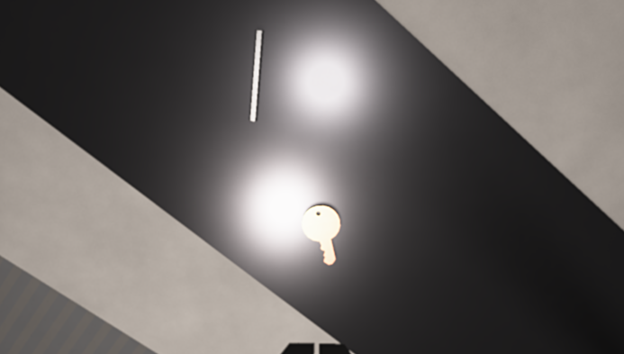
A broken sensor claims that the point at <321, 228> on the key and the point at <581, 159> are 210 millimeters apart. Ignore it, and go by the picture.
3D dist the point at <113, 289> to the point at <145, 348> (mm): 1137
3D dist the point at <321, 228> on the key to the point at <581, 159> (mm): 185
